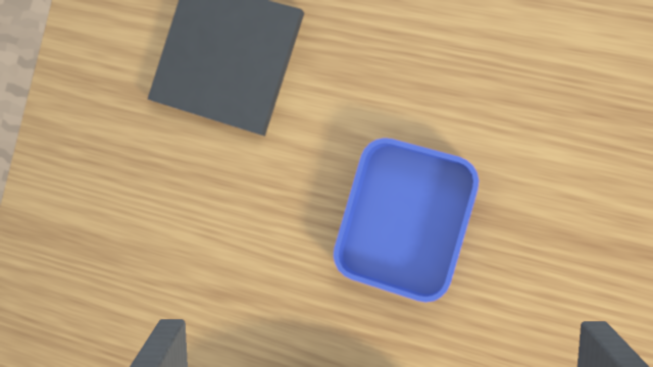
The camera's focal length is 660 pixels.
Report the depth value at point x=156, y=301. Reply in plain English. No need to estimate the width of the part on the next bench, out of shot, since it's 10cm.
It's 50cm away.
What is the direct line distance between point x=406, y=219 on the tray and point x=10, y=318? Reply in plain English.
Around 33cm.
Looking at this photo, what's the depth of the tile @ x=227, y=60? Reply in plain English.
Approximately 49cm.
